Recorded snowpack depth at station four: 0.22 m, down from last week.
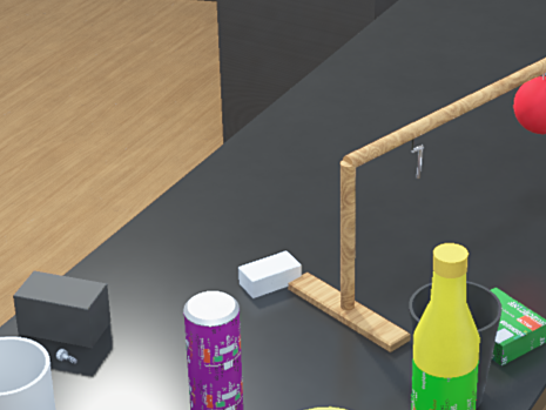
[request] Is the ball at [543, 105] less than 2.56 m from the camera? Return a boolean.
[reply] True
